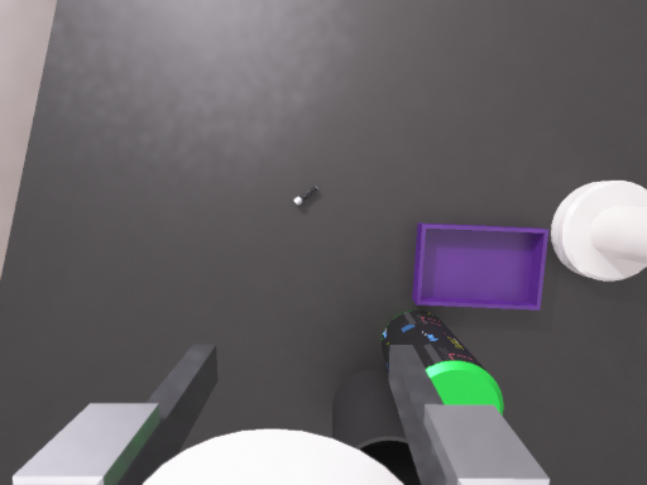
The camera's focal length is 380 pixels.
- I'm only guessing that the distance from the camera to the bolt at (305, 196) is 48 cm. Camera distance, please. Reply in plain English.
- Looks like 34.8 cm.
